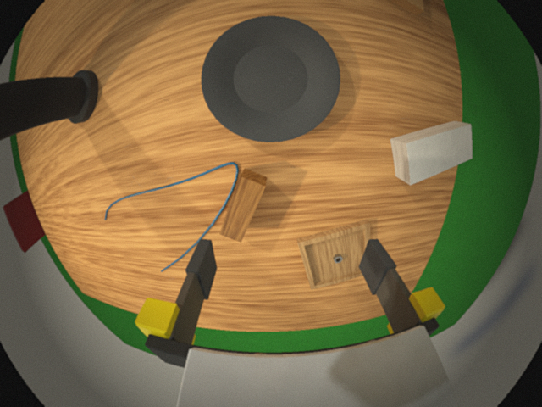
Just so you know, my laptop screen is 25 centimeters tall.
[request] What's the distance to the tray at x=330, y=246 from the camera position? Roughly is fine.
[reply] Looks like 26 centimeters.
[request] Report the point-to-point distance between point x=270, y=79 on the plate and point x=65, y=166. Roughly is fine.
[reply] ~42 centimeters
